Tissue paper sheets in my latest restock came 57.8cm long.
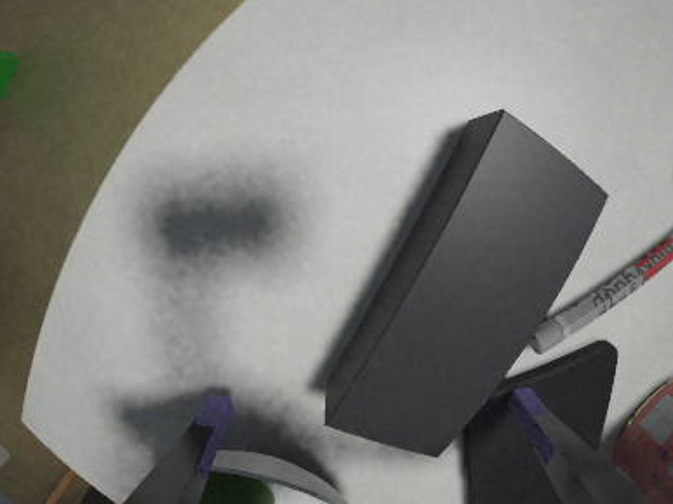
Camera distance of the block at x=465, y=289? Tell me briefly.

Measured from the camera, the block at x=465, y=289 is 7.9cm away.

